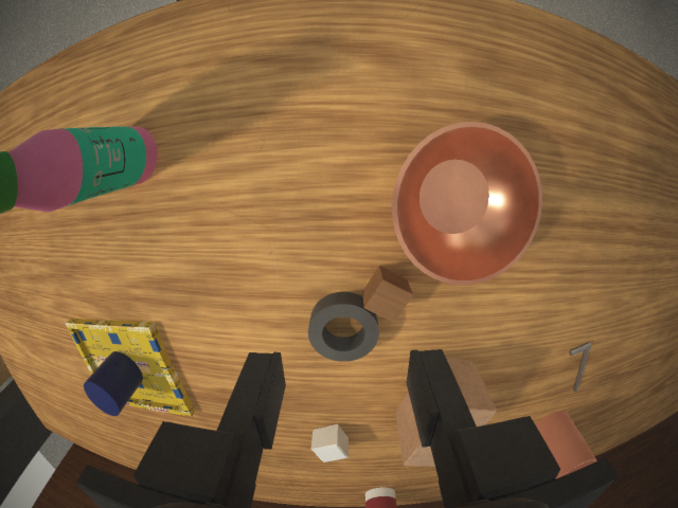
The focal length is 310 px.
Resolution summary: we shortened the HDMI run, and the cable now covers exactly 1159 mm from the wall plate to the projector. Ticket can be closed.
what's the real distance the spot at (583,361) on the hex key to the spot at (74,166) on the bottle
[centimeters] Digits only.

46.9

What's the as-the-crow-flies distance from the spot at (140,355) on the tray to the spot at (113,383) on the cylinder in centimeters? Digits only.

4.4

